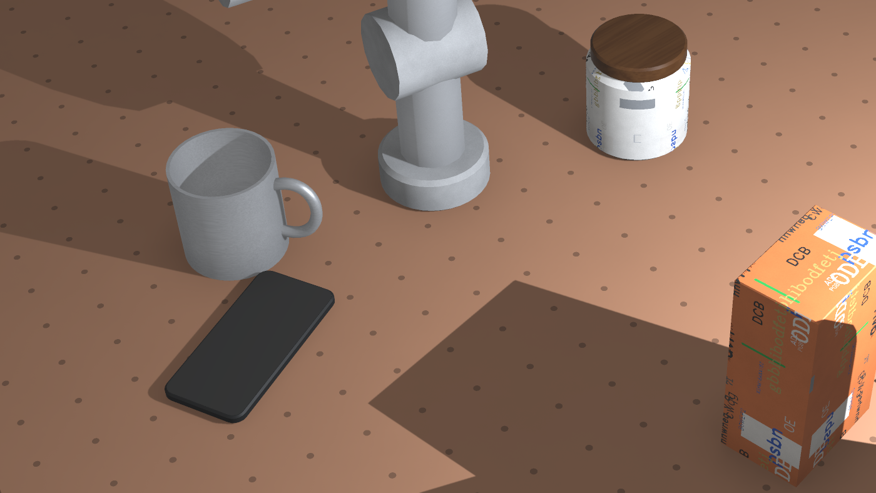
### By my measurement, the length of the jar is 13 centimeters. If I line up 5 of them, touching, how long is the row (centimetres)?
That comes to 65 cm.

